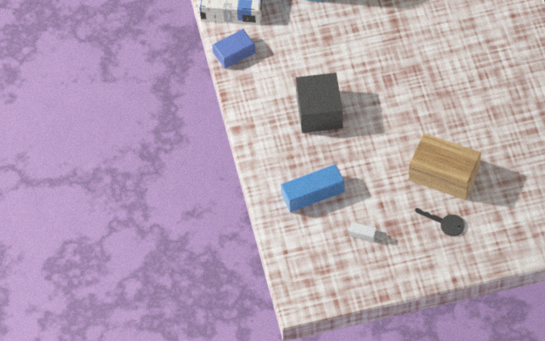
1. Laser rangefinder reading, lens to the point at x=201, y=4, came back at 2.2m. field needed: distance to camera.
2.2m
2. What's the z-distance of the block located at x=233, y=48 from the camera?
Approx. 2.2m
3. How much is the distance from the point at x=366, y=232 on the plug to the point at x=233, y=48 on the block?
Approx. 0.3m
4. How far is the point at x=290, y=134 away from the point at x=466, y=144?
Approx. 0.2m
